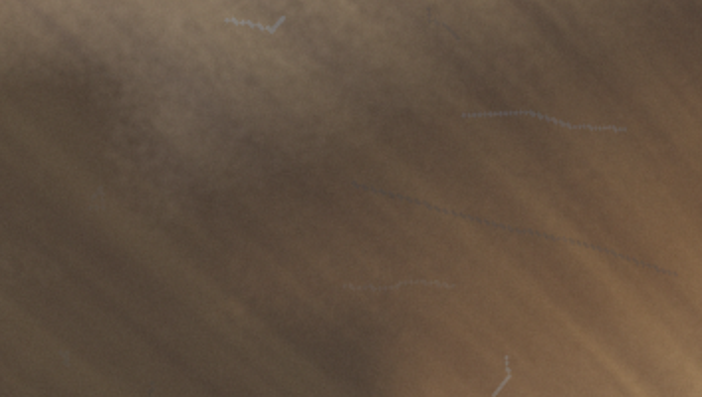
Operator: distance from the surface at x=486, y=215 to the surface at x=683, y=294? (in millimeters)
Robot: 51 mm
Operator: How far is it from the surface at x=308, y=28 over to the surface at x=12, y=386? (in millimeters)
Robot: 79 mm
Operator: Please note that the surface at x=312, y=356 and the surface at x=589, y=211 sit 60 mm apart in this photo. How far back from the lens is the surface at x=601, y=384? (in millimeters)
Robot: 158 mm
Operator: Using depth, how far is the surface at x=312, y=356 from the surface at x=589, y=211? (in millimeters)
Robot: 60 mm
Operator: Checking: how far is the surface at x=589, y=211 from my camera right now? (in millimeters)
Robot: 155 mm
